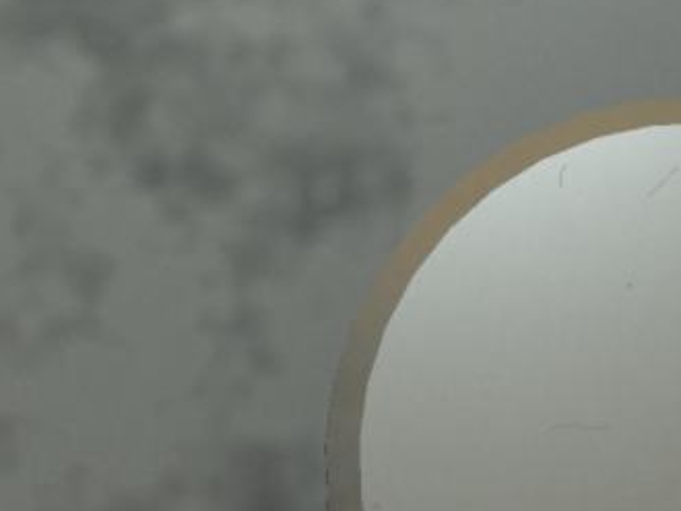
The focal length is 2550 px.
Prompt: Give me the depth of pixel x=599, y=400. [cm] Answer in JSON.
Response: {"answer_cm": 28.6}

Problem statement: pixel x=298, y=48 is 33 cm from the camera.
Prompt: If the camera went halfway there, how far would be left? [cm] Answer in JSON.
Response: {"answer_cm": 16.5}

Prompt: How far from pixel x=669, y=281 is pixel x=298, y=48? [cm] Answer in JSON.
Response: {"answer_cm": 6.7}

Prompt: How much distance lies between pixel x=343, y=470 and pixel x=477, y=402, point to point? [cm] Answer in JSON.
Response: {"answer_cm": 1.7}

